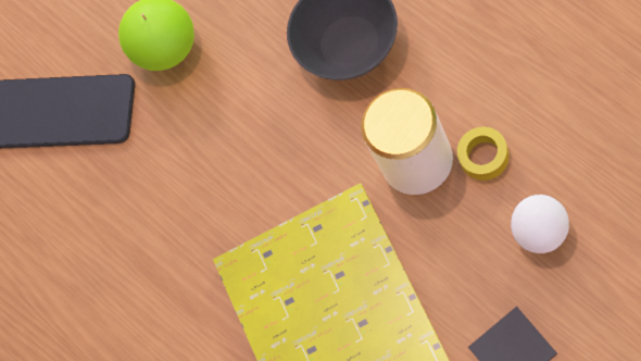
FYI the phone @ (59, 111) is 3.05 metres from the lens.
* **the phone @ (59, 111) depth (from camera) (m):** 3.05
